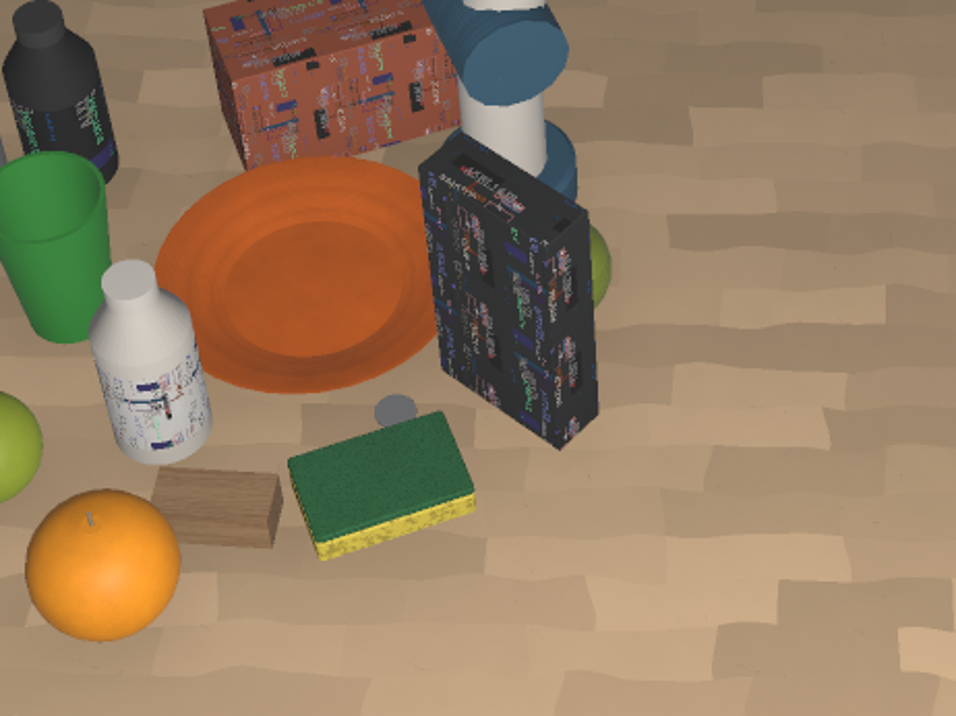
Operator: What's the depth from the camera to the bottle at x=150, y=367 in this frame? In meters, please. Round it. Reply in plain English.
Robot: Measured from the camera, the bottle at x=150, y=367 is 1.5 m away.
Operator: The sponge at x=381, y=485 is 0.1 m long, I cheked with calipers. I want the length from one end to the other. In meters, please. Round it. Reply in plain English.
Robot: Along its longest axis, the sponge at x=381, y=485 measures 0.1 m.
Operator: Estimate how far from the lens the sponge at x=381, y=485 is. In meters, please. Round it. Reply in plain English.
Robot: The distance from the camera to the sponge at x=381, y=485 is 1.6 m.
